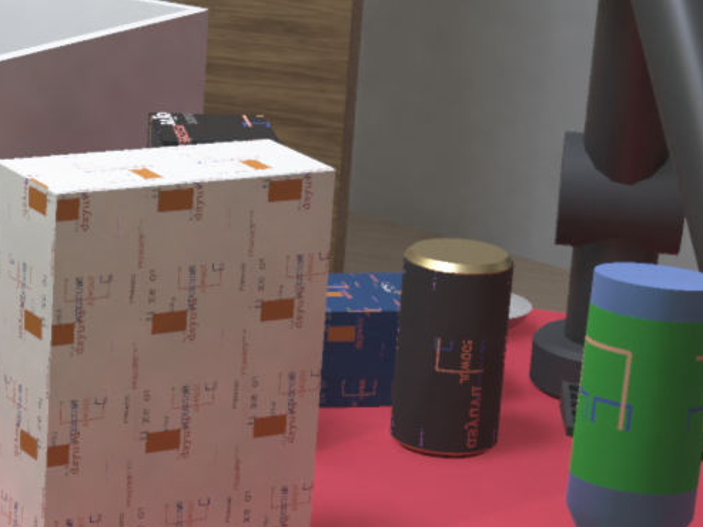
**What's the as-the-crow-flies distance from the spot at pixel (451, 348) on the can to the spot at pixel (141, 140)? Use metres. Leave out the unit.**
0.27

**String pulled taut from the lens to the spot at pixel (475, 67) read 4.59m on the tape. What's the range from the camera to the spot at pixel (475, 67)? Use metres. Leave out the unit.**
4.59

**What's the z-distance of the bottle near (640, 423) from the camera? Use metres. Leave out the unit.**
1.25

